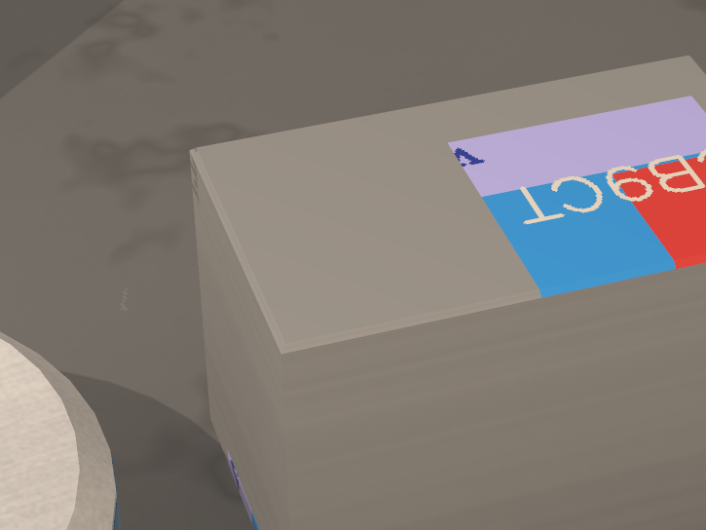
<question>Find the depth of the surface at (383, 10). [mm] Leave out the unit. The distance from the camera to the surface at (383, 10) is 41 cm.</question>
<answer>410</answer>
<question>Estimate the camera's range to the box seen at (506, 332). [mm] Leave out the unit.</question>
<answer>258</answer>
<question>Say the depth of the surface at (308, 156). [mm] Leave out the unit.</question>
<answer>280</answer>
